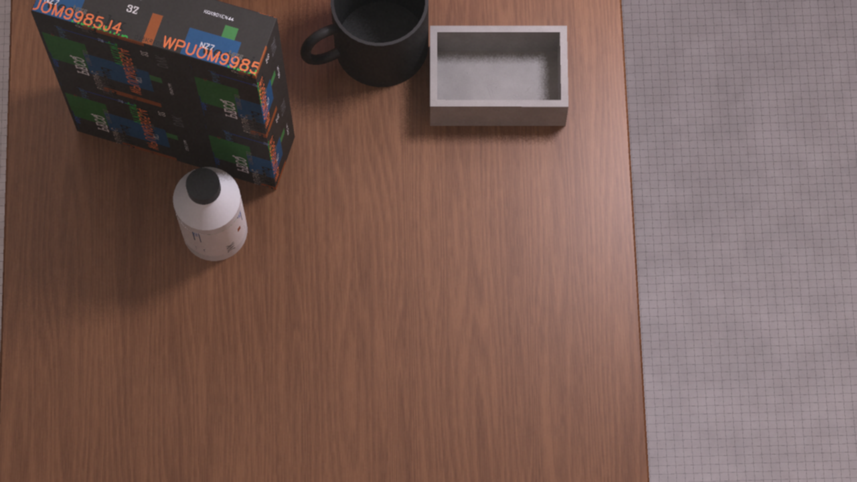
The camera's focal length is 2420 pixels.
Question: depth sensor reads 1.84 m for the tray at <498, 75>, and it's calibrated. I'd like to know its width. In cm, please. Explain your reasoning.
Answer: Depth ≈ 184.0 cm (given)
Edges: (430, 75), (567, 75)
Size in pixels = 567 − 430 = 137 px
Physical size = depth × size in pixels / focal length = 184.0 × 137 / 2420 = 10.4 cm
